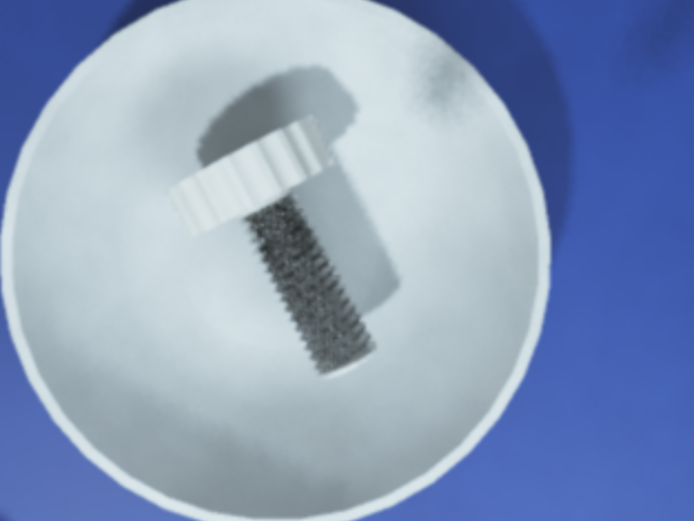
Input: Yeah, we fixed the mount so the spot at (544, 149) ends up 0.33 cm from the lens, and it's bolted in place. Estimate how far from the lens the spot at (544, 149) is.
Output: About 30.5 cm, going by the photo. Is 0.33 cm a typo?
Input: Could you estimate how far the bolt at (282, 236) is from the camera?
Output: 26.4 cm
